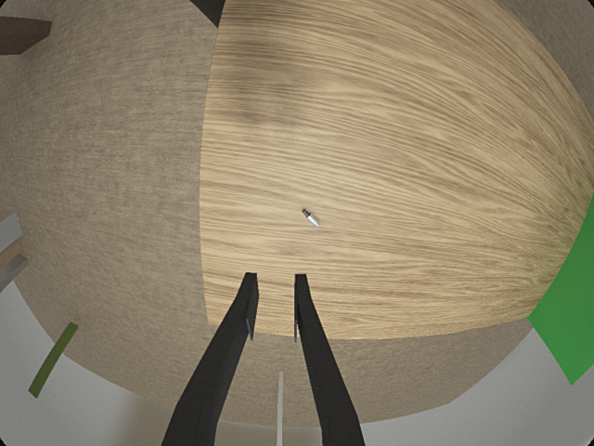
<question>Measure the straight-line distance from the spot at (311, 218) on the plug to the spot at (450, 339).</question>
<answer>2.429 meters</answer>
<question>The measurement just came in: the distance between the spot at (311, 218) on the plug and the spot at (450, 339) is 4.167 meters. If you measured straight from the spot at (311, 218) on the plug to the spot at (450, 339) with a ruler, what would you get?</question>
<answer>4.167 meters</answer>
